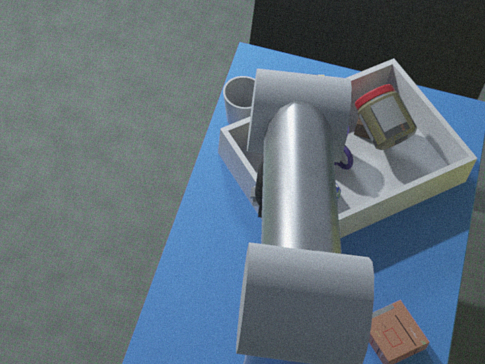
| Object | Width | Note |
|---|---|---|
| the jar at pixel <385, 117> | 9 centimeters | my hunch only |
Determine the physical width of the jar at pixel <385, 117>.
Roughly 8 centimeters.

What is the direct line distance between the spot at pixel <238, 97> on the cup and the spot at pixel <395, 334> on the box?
Just about 55 centimeters.

